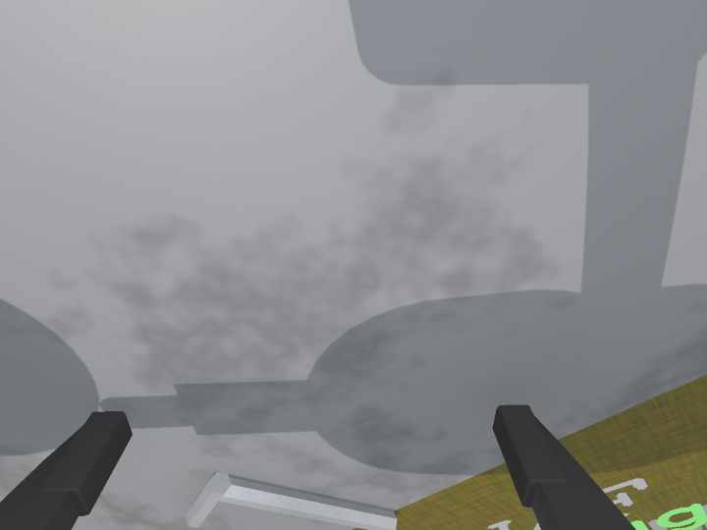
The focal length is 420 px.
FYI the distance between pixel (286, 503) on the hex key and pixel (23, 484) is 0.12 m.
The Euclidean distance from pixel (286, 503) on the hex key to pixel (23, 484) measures 0.12 m.
